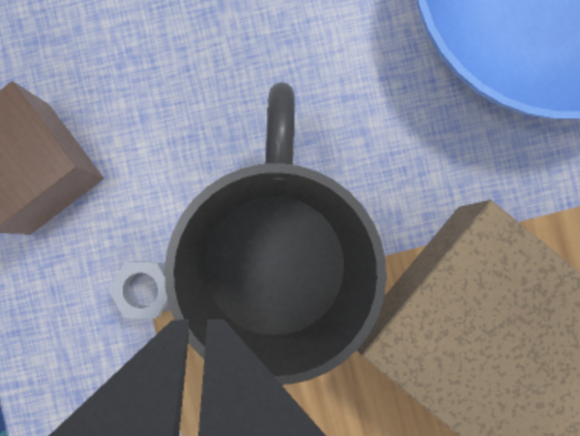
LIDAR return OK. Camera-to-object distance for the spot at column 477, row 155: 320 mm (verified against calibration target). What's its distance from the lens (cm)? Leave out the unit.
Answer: 32
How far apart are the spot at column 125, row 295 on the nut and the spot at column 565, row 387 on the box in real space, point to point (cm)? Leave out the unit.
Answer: 19.6
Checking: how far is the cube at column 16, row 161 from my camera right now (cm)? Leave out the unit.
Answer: 26.8
